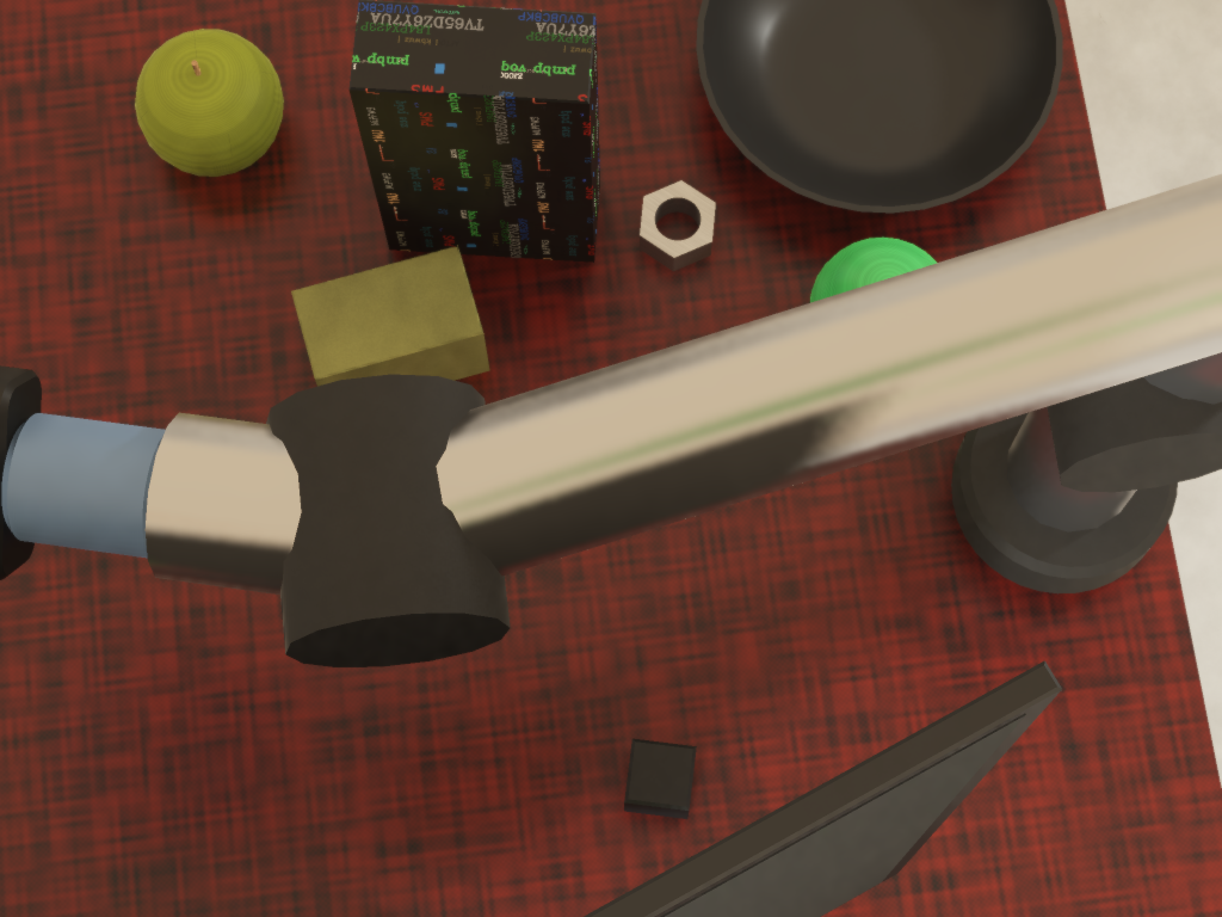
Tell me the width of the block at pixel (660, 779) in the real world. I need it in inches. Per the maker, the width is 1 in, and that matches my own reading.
The answer is 1 in.
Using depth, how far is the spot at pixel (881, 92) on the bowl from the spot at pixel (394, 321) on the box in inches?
Straight line: 9.6 in.
